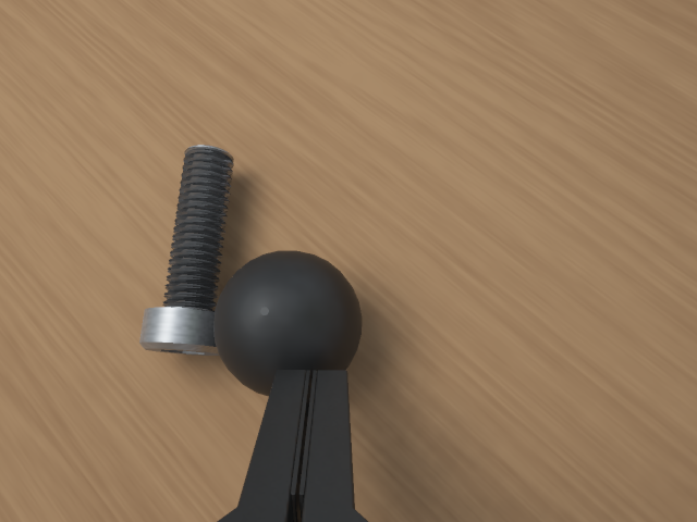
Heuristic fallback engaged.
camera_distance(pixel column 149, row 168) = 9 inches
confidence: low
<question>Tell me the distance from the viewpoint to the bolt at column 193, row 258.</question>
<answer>approx. 6 inches</answer>
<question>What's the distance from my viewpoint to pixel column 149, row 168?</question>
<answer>approx. 7 inches</answer>
